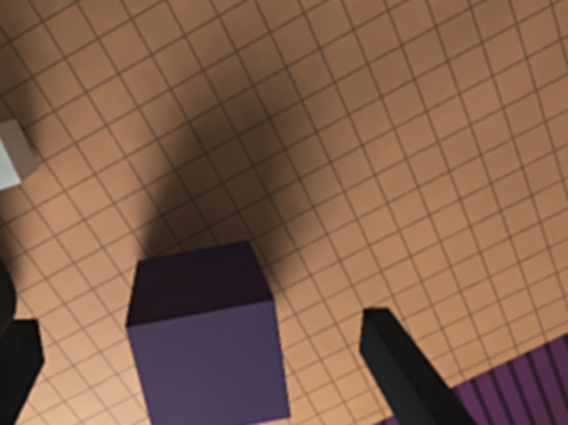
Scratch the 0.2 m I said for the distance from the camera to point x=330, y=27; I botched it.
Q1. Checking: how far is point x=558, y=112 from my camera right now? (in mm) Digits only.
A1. 205

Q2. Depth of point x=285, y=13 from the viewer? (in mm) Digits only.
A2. 162

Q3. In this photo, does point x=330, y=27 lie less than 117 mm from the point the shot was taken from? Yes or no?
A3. no

